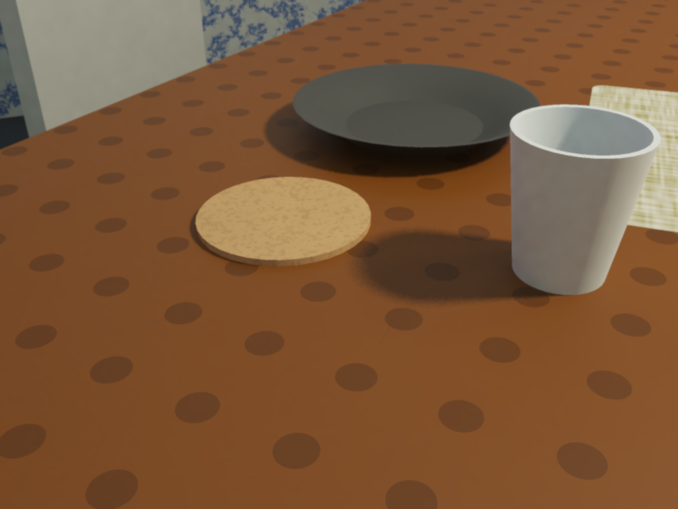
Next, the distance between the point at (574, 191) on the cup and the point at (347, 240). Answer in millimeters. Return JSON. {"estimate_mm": 128}
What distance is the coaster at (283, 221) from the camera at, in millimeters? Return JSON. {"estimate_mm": 413}
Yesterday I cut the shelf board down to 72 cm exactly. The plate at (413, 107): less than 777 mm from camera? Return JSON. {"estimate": true}
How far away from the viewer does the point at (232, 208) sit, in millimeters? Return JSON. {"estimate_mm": 428}
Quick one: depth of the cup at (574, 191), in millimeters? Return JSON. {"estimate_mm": 318}
